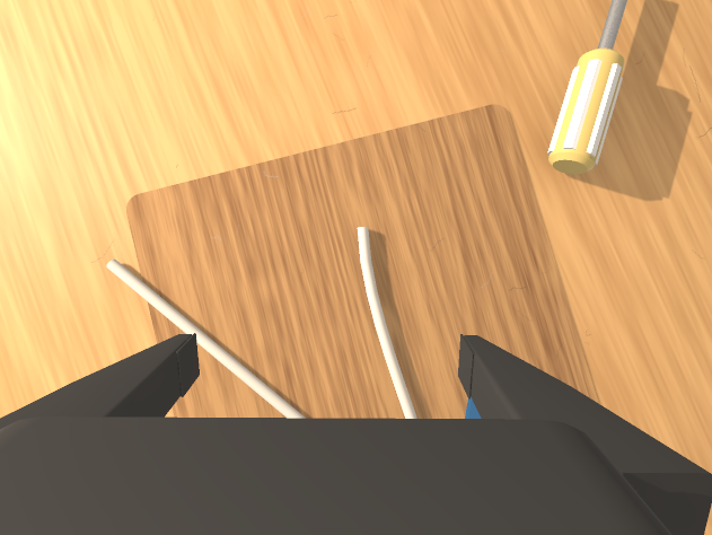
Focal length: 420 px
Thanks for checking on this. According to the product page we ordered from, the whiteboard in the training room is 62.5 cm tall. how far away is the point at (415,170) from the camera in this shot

24.5 cm

